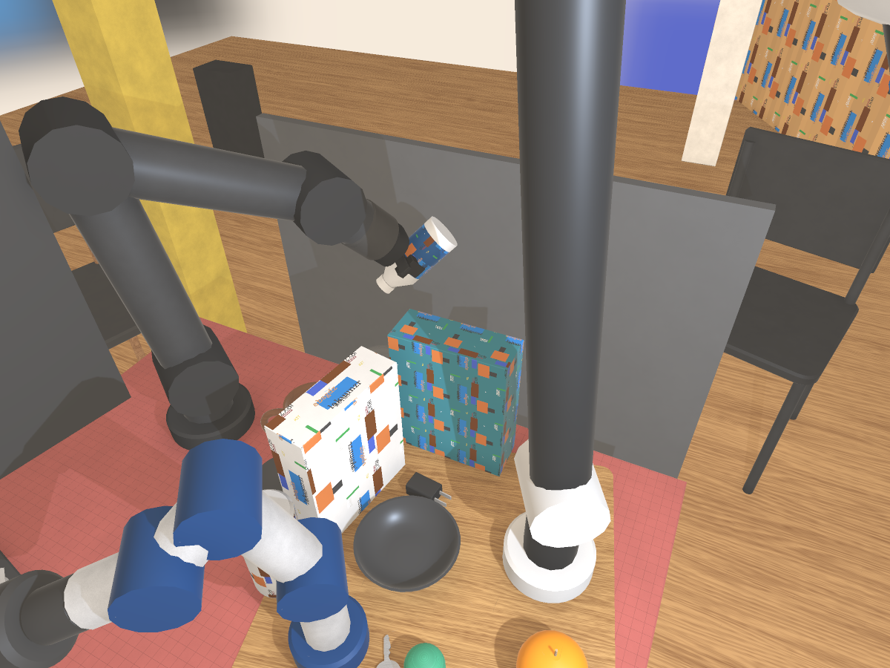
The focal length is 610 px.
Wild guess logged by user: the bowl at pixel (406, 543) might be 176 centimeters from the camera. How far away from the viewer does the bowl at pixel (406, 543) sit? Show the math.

Actual span ~ 12.7 cm
Edges: (353, 544), (460, 544)
Apparent span = 460 - 353 = 107 px
Depth = focal length * actual span / apparent span = 610 * 12.7 / 107 = 72.4 cm
